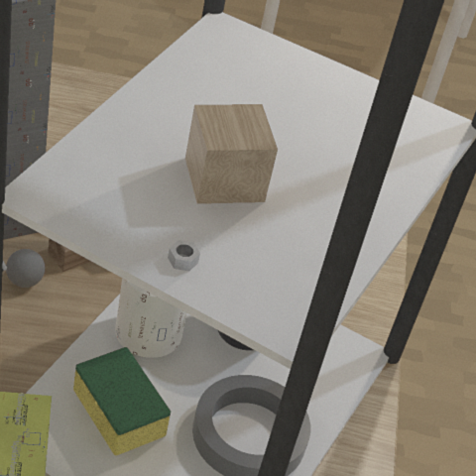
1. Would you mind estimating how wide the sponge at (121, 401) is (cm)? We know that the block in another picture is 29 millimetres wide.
approx. 6.3 centimeters
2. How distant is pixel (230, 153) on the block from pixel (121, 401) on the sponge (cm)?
approx. 30.9 centimeters
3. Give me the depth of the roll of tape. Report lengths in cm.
approx. 111.4 centimeters
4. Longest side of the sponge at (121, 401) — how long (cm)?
approx. 9.2 centimeters
